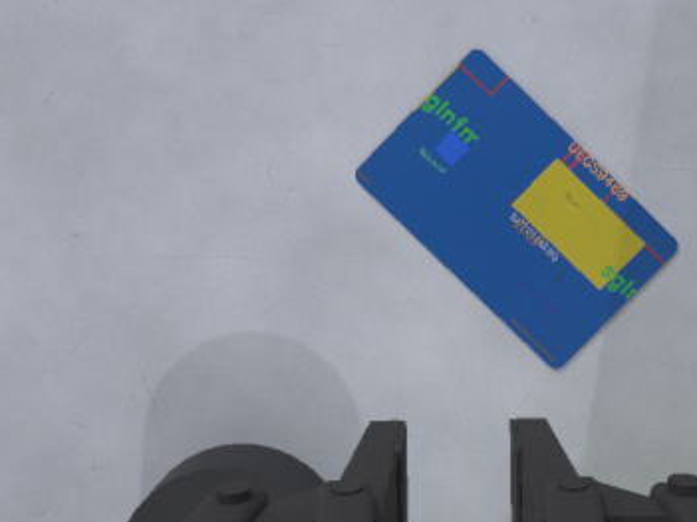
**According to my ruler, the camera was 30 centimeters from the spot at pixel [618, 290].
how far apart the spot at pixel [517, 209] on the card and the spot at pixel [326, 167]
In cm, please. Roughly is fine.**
7 centimeters

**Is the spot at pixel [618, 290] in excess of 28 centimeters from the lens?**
Yes

